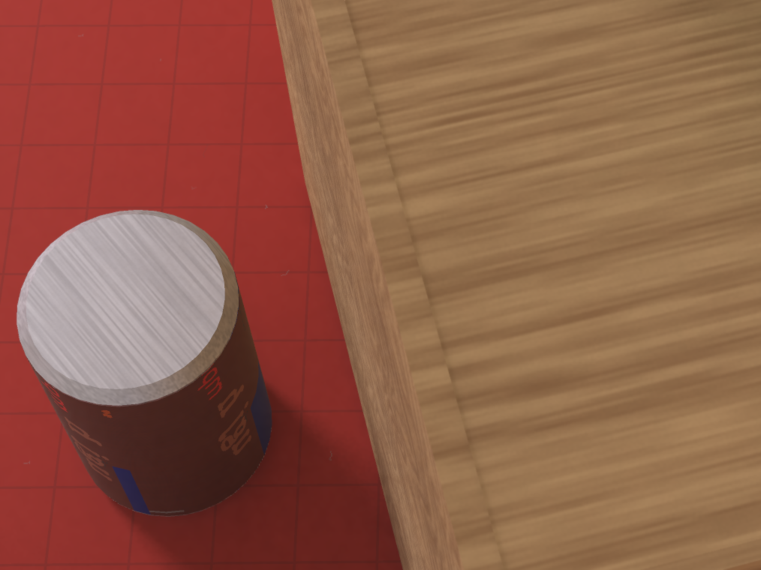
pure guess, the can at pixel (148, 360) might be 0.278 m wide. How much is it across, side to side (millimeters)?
73 mm
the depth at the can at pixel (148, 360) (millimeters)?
592 mm
